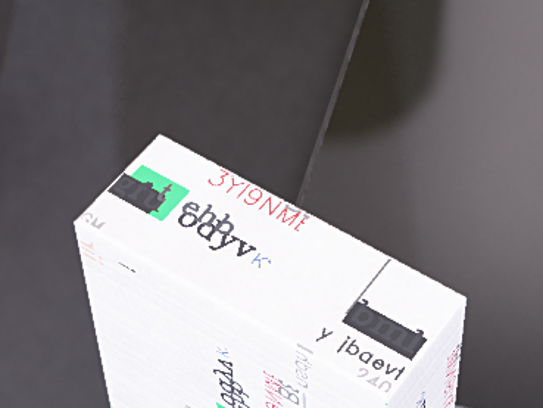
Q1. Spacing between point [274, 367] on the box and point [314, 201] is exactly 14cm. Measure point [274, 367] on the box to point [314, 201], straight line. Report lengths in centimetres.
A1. 14cm

